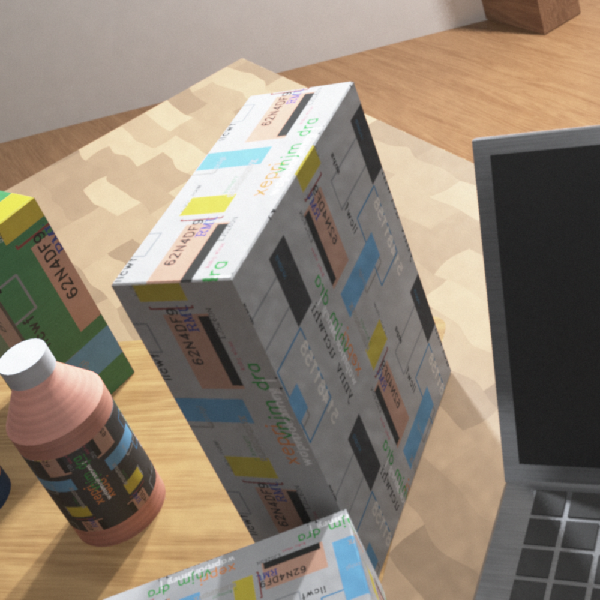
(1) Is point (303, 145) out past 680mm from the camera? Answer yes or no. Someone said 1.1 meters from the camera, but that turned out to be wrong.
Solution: No
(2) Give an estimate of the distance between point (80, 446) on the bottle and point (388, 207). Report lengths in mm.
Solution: Close to 224mm.
